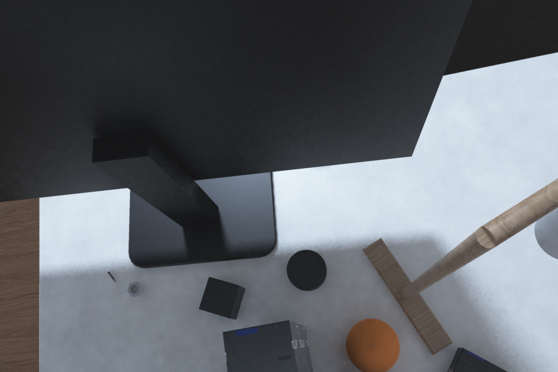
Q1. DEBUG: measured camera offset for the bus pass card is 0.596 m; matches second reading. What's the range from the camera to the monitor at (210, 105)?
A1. 0.414 m

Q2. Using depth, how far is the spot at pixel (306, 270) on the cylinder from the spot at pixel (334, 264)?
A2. 0.044 m

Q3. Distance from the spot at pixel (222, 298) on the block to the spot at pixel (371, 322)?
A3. 0.194 m

